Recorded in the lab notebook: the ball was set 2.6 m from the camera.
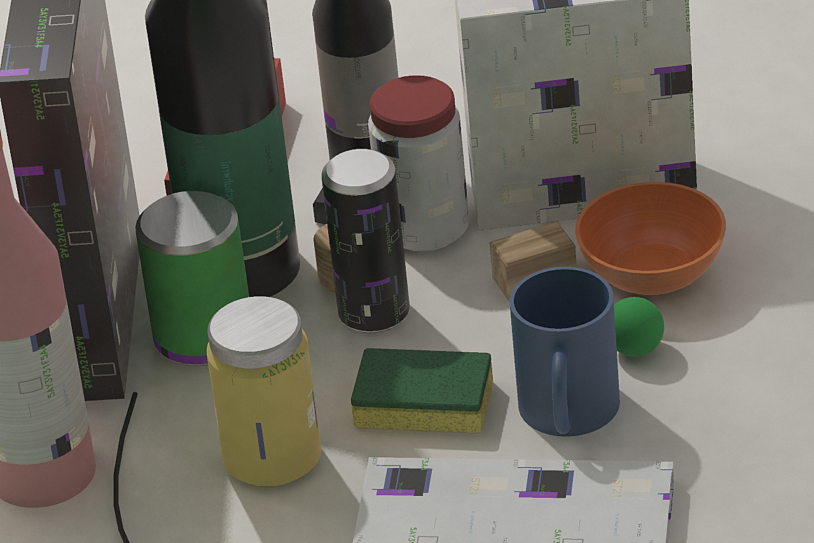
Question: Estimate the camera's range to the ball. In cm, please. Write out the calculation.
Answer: Distance: about 260.0 cm (as stated)
Answer: 260.0 cm
